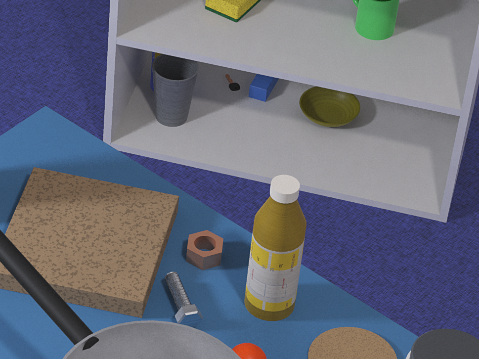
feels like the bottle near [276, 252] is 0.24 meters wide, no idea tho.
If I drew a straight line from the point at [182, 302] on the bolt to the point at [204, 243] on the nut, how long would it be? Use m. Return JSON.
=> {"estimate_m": 0.11}
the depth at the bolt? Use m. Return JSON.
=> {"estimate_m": 2.17}
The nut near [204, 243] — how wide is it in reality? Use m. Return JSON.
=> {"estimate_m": 0.04}
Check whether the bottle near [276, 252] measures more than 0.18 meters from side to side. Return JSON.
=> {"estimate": false}
